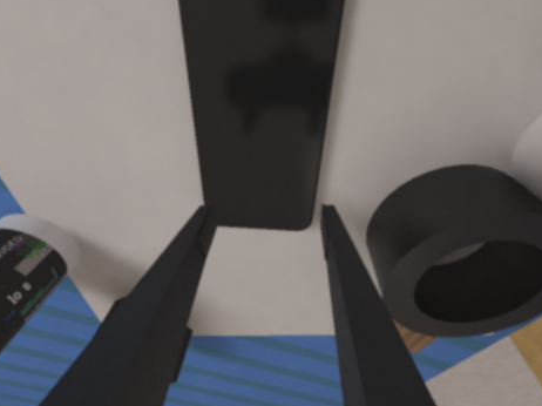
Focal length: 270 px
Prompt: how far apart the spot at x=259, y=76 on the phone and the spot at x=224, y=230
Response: 117mm

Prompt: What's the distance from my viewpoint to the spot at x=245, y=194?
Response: 178mm

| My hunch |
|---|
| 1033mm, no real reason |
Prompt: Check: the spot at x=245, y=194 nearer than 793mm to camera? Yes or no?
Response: yes

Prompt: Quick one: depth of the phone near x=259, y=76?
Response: 133mm

